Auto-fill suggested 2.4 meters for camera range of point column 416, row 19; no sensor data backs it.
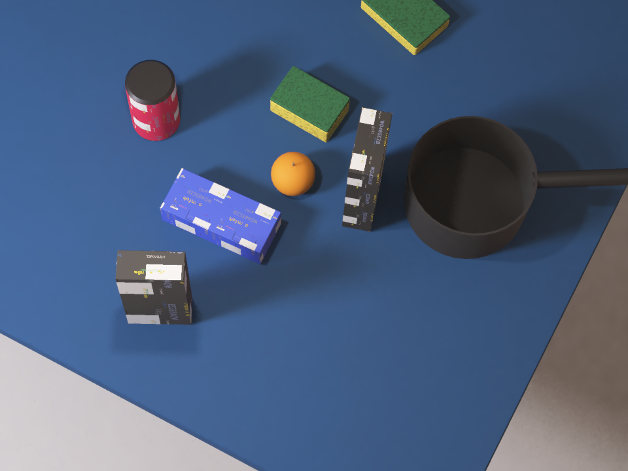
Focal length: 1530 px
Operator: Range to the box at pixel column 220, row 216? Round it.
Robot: It's about 2 meters away.
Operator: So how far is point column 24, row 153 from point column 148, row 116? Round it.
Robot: Straight line: 0.2 meters.
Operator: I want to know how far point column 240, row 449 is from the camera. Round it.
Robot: Point column 240, row 449 sits about 2 meters away.
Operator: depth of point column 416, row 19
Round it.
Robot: It's about 2.2 meters away.
